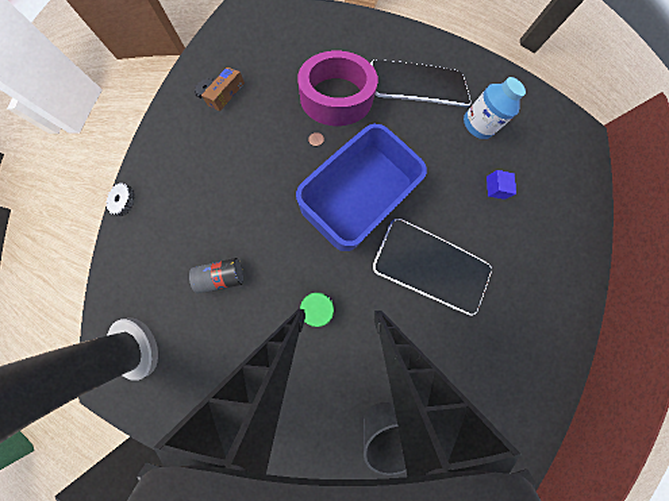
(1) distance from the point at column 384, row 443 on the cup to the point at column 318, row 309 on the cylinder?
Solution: about 0.197 m
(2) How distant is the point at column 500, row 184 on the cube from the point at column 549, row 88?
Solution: about 0.333 m
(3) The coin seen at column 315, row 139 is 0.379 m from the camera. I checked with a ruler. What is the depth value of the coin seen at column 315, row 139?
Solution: 0.379 m
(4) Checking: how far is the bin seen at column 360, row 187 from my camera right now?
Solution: about 0.372 m
